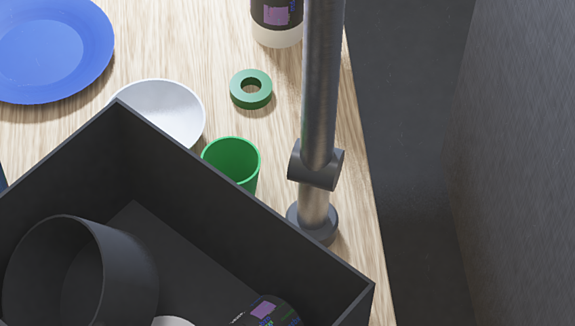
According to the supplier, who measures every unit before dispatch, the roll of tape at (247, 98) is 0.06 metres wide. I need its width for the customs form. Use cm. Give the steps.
True size = 6.0 cm, as given
No estimate is needed, so the answer is 6.0 cm.
